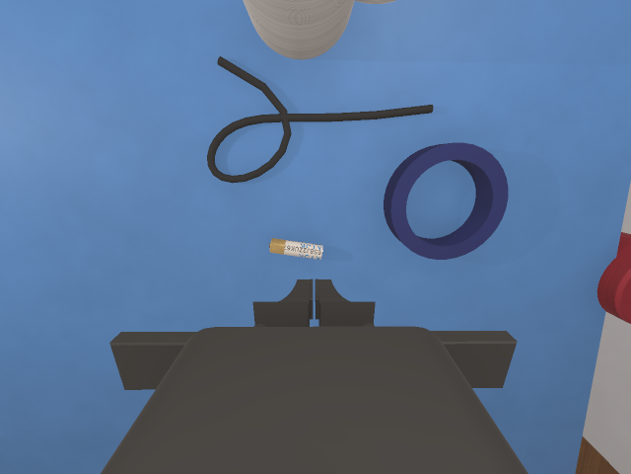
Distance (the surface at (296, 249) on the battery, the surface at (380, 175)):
10.4 centimetres.
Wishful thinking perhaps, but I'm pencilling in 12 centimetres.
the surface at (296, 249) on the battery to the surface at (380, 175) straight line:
10.4 centimetres.
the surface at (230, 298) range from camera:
27.3 centimetres.
